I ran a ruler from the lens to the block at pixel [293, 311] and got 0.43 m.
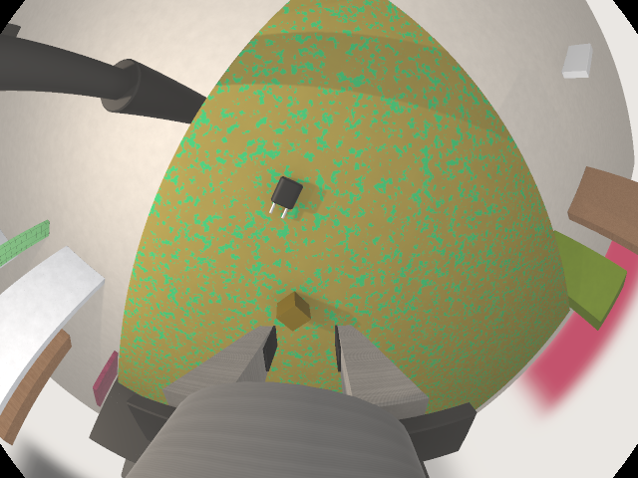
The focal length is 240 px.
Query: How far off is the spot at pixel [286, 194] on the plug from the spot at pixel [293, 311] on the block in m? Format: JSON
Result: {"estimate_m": 0.216}
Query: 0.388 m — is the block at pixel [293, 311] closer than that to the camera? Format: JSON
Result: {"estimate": false}
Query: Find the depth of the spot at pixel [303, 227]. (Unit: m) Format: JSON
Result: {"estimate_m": 0.422}
